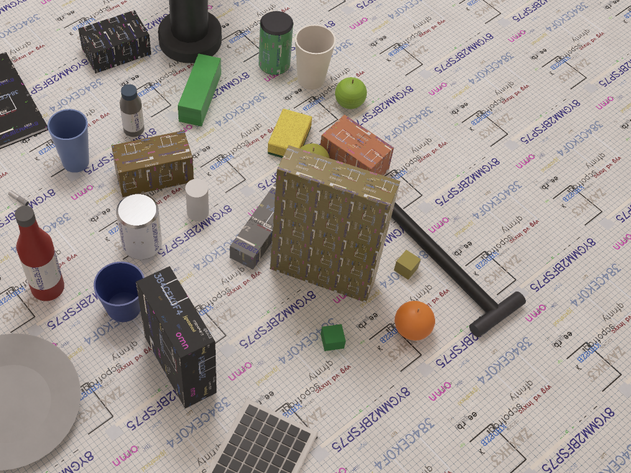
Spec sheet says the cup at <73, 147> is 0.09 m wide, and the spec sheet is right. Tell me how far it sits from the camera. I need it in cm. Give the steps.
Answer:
Real size = 9.0 cm (from the question)
Endpoints: (55, 147), (88, 133)
Apparent size = √((88 − 55)² + (147 − 133)²) = 36 px
Focal length ≈ 960 px
Distance = focal length × real size ÷ apparent size = 960 × 9.0 ÷ 36 = 240.0 cm
